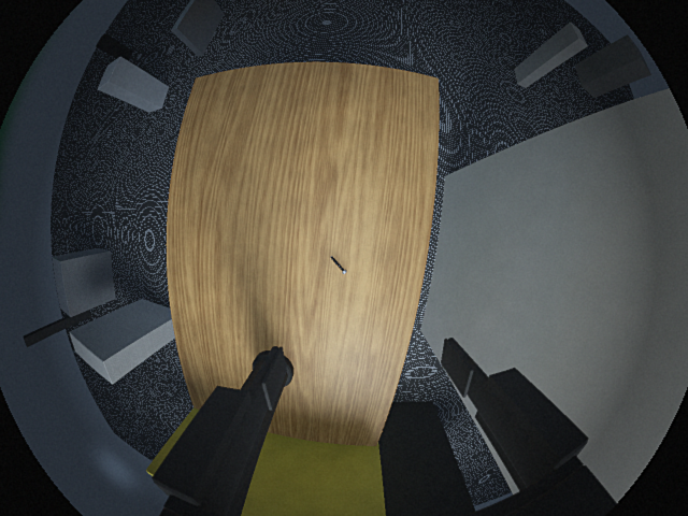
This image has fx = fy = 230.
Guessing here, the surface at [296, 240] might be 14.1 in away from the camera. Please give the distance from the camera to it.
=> around 15.4 in
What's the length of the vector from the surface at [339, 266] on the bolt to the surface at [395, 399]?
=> around 57 in
